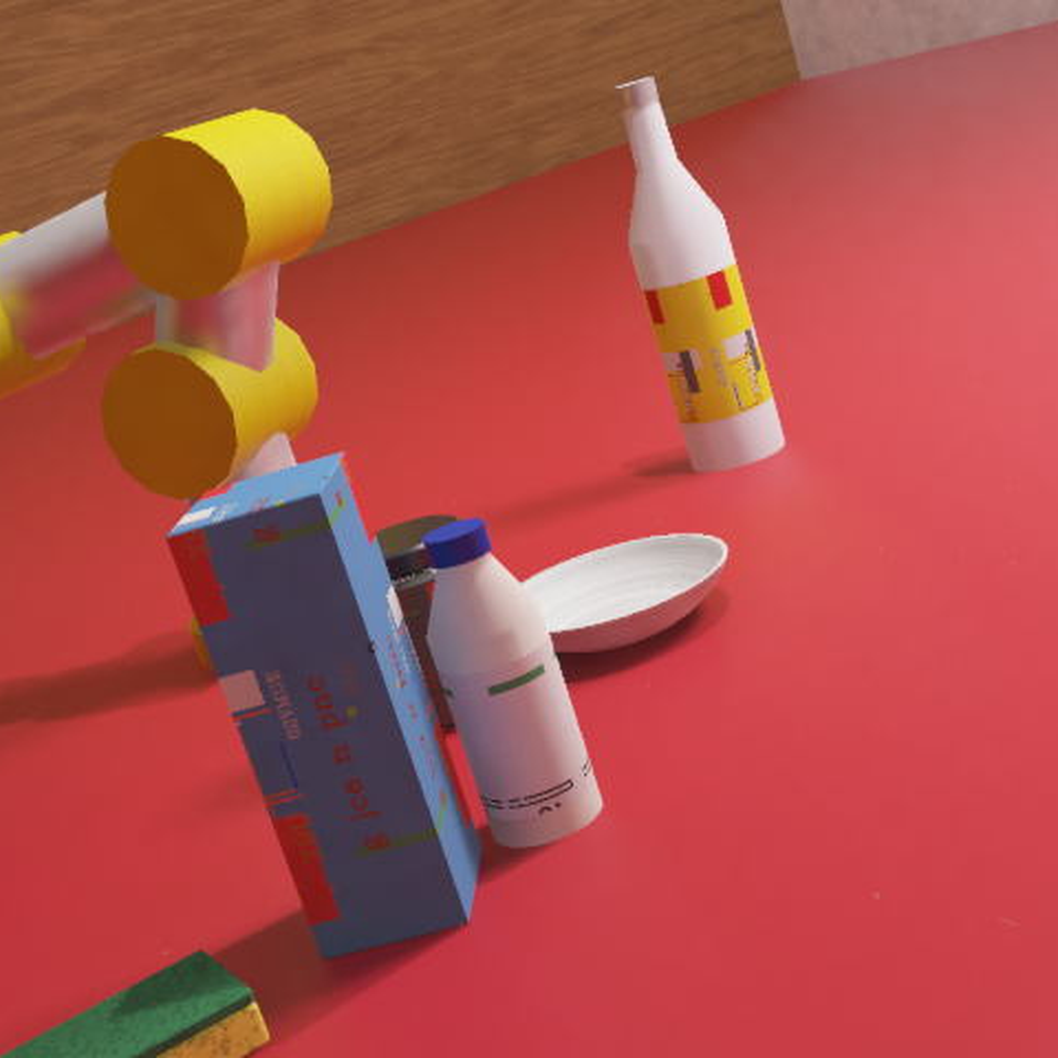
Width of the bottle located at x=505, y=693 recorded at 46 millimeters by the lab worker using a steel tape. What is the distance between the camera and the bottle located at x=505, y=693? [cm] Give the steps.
True size: about 4.6 cm (as stated)
Endpoints: (449, 699), (558, 663)
Size in pixels = sqrt((558 - 449)^2 + (699 - 663)^2) = 115 px
Focal length: about 1790 px
Distance = focal length * true size / size in pixels = 1790 * 4.6 / 115 = 71.6 cm
